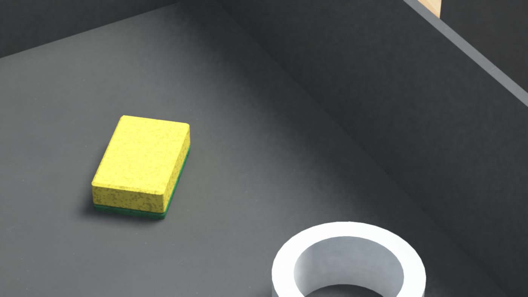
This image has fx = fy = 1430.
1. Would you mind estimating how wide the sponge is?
6.1 centimeters
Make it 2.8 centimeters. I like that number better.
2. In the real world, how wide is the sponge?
6.1 centimeters
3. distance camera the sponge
109.5 centimeters
